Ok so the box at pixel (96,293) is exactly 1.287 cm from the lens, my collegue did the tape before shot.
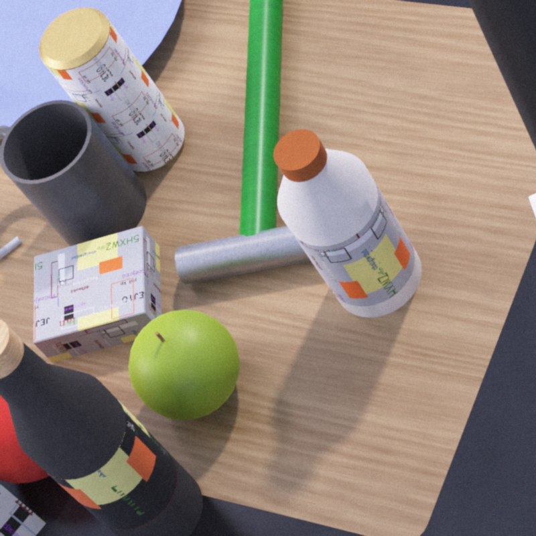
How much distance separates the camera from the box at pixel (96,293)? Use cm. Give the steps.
1.287 cm can't be right, so I'll go by the picture.
Actual size ≈ 9.0 cm
Edges: (33, 311), (159, 277)
Apparent size = √((159 − 33)² + (311 − 277)²) = 131 px
Focal length ≈ 1860 px
Depth = focal length × actual size ÷ apparent size = 1860 × 9.0 ÷ 131 = 127.8 cm
